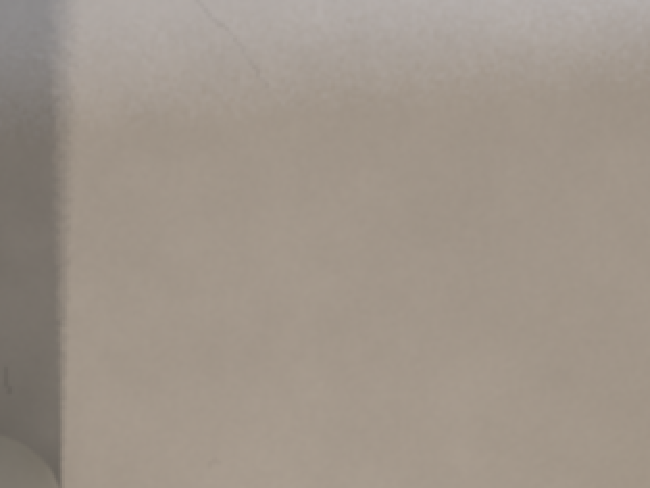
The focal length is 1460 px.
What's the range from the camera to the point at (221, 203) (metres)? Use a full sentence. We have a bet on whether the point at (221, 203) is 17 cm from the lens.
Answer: In camera coordinates, the point at (221, 203) has a depth of 0.132 m.
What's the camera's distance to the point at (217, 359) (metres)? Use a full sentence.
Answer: The scene depth at the point at (217, 359) is 0.138 m.
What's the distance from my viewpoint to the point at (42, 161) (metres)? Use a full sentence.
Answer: Seen from the camera, the point at (42, 161) lies at a depth of 0.127 m.
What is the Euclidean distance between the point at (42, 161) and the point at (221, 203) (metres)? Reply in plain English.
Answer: Straight-line distance, the point at (42, 161) to the point at (221, 203): 0.017 m.
